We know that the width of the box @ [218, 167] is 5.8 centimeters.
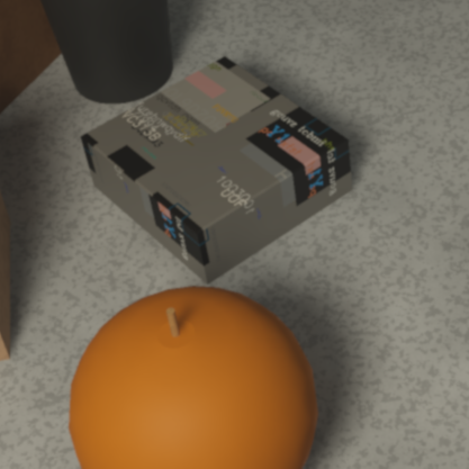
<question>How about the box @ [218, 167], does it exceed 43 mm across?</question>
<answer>yes</answer>
